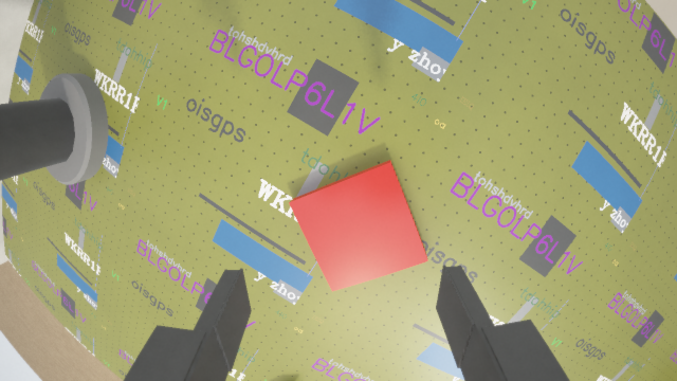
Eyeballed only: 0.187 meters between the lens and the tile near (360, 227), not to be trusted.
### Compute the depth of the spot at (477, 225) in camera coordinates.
0.175 meters

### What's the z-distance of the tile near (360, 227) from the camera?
0.177 meters

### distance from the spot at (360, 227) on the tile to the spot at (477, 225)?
0.069 meters

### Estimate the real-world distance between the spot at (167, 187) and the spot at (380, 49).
0.163 meters

